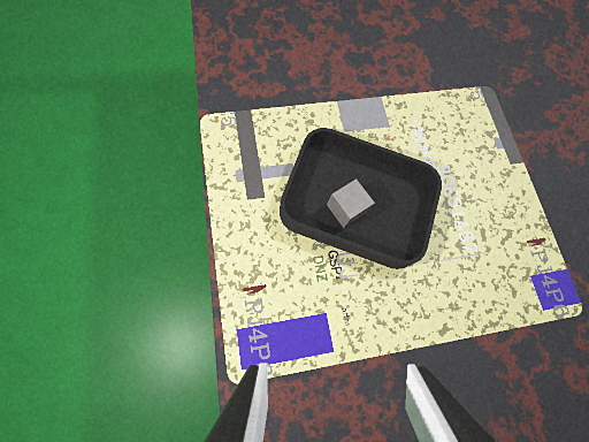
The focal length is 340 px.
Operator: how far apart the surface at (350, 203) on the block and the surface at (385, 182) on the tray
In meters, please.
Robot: 0.084
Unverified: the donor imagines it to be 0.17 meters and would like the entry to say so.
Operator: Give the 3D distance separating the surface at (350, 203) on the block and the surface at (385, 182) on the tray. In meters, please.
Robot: 0.084
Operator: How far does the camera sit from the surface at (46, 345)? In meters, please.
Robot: 0.929
